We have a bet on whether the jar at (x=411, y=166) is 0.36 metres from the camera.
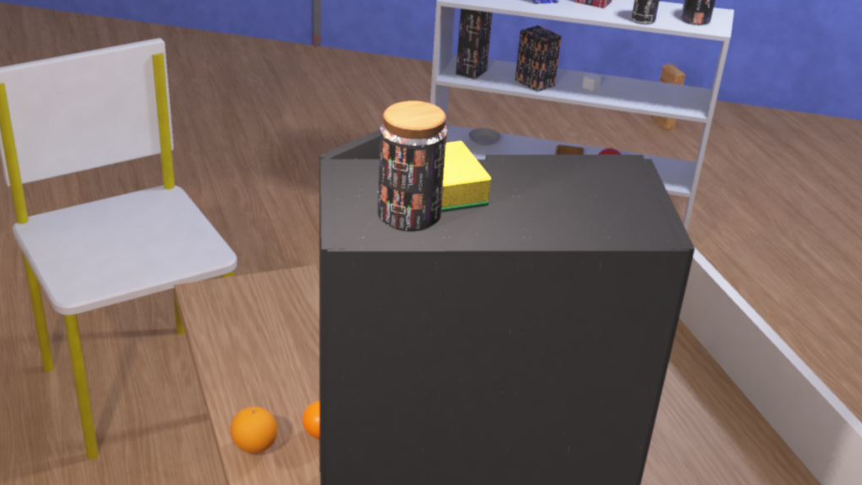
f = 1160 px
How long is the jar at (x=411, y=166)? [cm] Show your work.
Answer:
Depth ≈ 138.9 cm
Endpoints: (409, 231), (414, 102)
Apparent size = sqrt((414 - 409)^2 + (231 - 102)^2) = 129 px
Real size = depth * apparent size / focal length = 138.9 * 129 / 1160 = 15.4 cm
